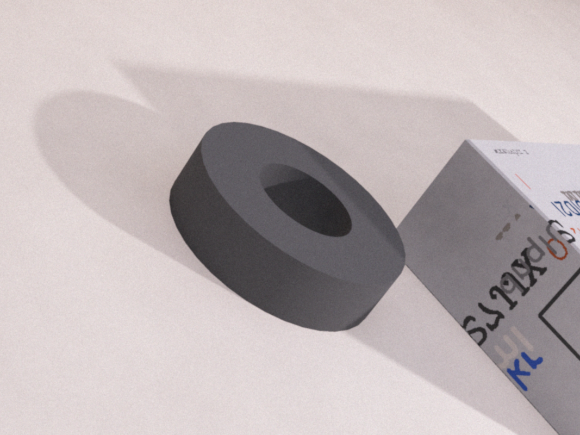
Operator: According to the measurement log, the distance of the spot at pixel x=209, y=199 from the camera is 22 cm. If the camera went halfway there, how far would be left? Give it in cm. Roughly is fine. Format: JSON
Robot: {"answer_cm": 11}
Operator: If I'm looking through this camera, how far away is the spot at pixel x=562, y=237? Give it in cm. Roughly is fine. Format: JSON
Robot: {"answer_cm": 25}
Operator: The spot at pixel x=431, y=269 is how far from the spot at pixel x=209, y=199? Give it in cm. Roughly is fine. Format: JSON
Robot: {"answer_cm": 7}
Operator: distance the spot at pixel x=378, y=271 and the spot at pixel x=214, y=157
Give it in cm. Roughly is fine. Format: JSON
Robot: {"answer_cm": 4}
